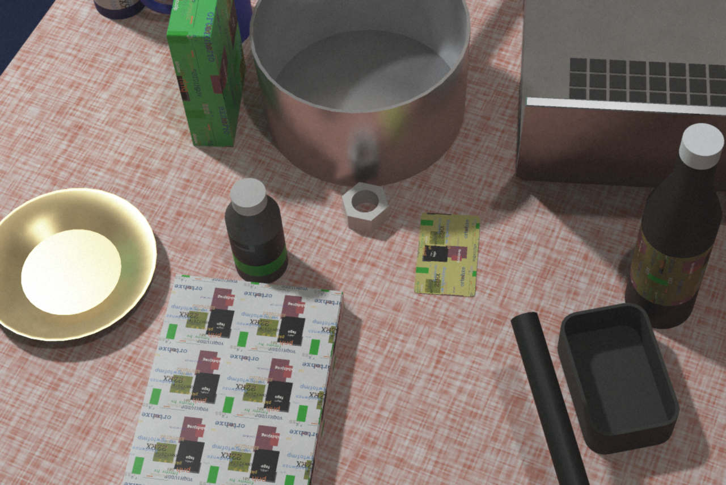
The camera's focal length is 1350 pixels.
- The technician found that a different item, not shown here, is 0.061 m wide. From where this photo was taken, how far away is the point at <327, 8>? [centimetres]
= 133
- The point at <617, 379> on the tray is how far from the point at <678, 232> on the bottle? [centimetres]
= 15.7
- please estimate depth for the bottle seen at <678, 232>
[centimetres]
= 105
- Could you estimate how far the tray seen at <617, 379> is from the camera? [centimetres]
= 114.3
